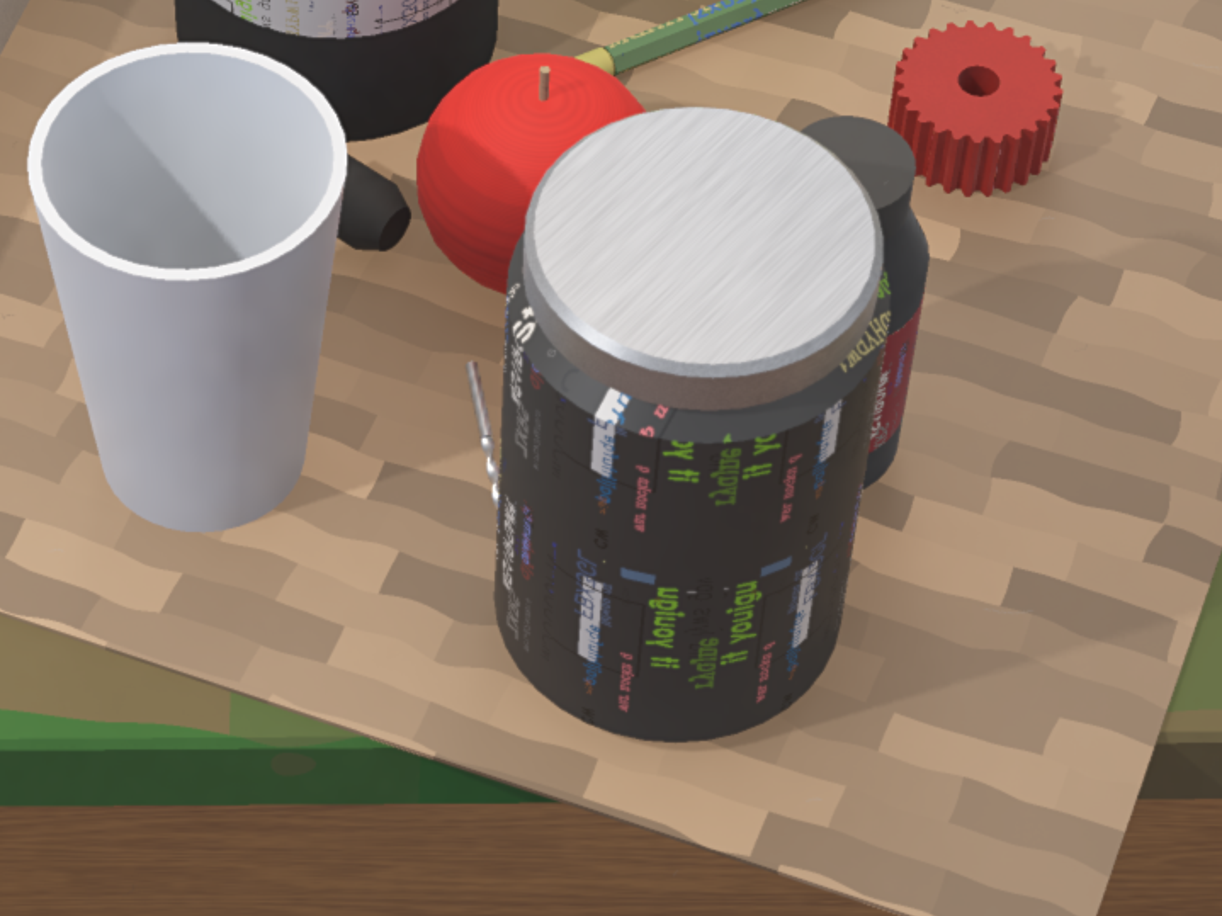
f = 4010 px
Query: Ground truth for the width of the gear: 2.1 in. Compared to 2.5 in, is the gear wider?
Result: No.
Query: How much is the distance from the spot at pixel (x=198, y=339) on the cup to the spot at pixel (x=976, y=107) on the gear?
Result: 12.1 in.
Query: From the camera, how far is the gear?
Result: 51.6 in.
